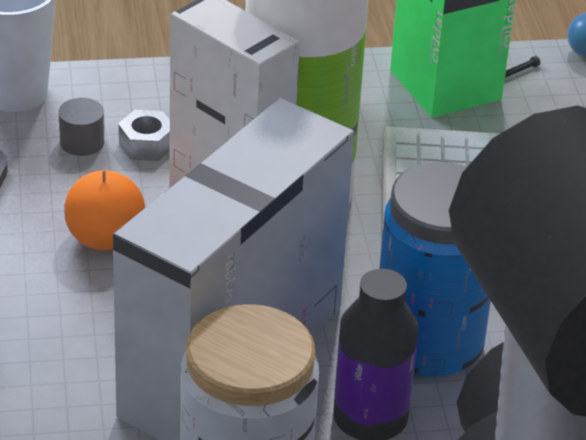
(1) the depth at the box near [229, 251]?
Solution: 4.1 feet.
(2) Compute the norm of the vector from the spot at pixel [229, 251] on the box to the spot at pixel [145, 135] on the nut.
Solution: 1.1 feet.
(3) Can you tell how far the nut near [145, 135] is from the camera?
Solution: 5.1 feet.
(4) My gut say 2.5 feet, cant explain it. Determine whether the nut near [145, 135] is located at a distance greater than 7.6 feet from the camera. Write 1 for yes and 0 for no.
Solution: 0
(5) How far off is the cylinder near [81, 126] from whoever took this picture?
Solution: 5.1 feet.
